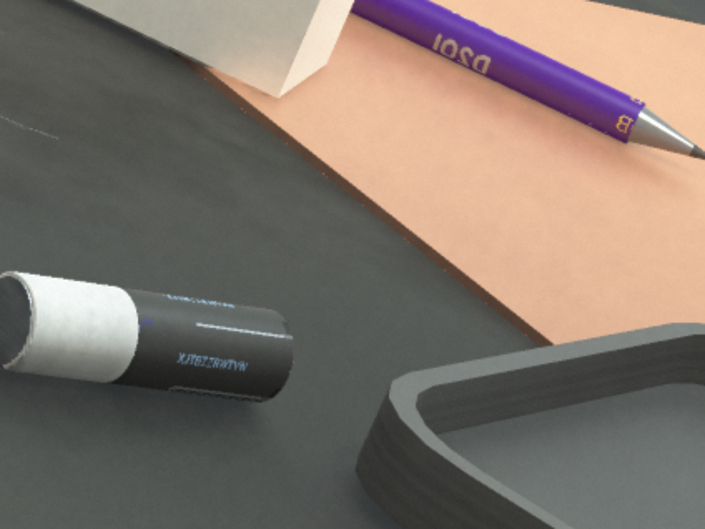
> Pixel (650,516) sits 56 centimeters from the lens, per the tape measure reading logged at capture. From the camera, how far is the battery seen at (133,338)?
About 52.5 centimeters.
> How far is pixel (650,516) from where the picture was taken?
56 centimeters.
